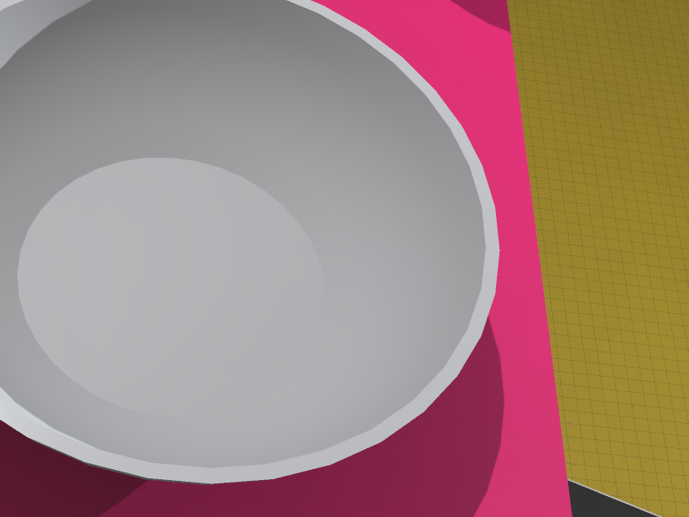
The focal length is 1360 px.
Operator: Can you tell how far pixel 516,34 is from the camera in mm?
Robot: 959 mm
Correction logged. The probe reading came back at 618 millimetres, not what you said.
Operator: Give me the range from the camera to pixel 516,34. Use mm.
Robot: 618 mm
